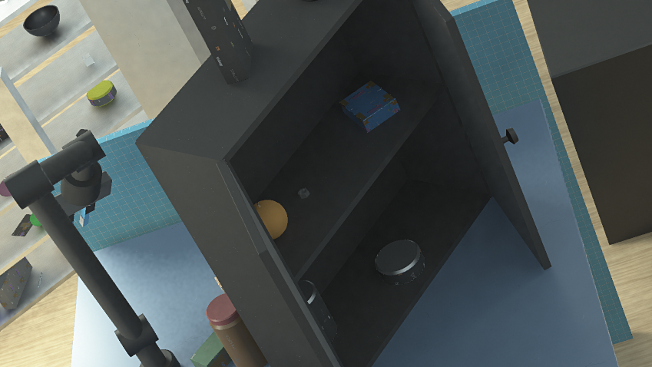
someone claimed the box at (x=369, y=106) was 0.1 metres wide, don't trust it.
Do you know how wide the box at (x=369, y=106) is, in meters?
~0.08 metres.
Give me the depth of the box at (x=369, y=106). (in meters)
~2.55 metres.
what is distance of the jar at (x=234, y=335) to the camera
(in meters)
~2.59 metres.
